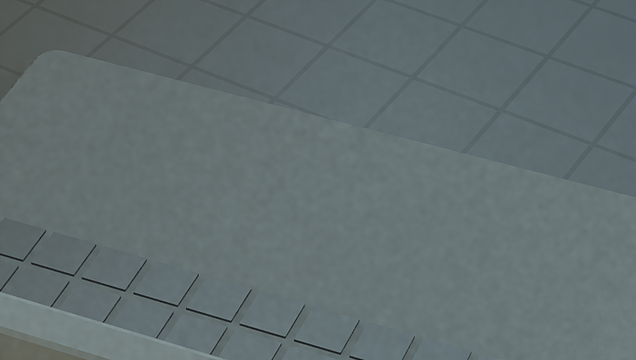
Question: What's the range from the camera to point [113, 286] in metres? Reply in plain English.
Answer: Close to 0.667 m.

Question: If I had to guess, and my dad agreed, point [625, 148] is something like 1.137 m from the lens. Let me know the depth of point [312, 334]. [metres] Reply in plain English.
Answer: Estimated at 0.649 m.

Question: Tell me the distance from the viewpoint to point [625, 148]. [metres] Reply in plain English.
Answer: Looks like 0.736 m.

